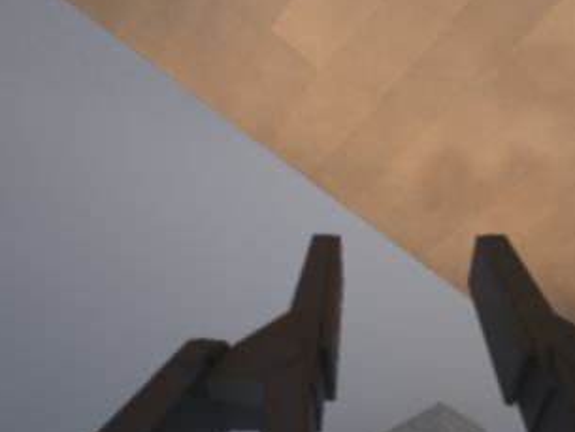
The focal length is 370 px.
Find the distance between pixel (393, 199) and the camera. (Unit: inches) 10.9
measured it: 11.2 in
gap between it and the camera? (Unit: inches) 11.2
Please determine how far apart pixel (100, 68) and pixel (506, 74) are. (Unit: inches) 42
